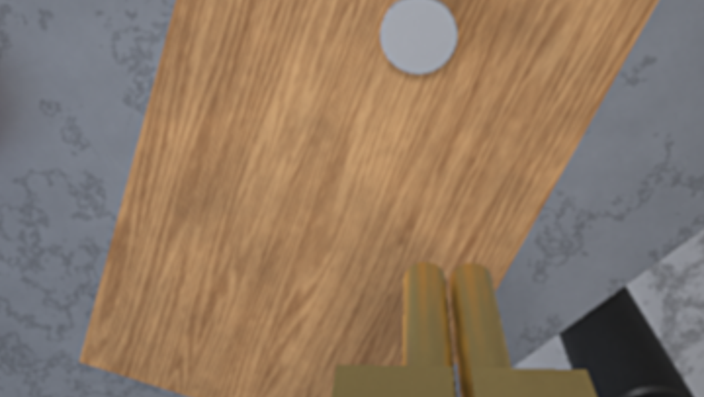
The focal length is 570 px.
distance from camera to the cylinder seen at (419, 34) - 35.5 cm
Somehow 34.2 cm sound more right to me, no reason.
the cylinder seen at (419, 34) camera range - 35.5 cm
